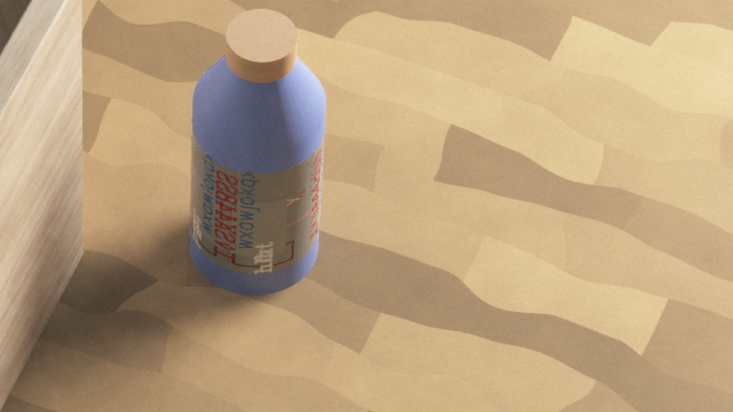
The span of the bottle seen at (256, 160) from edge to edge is 0.06 m.
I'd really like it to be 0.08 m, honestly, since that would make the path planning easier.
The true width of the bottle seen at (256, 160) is 0.06 m.
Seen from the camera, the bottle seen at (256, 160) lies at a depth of 1.91 m.
